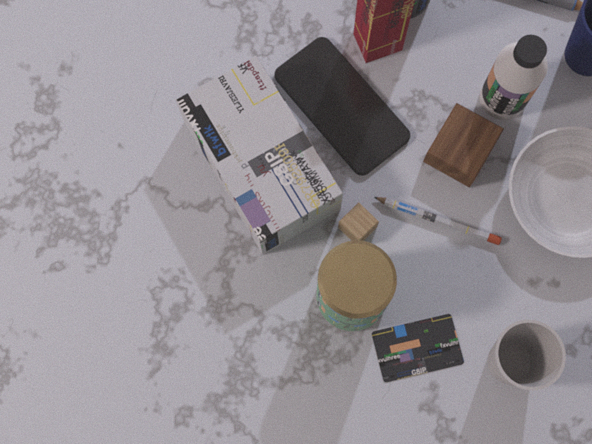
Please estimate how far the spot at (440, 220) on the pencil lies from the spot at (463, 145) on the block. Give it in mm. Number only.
83
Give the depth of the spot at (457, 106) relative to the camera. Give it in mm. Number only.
924
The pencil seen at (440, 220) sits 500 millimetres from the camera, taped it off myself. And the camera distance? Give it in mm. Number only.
500
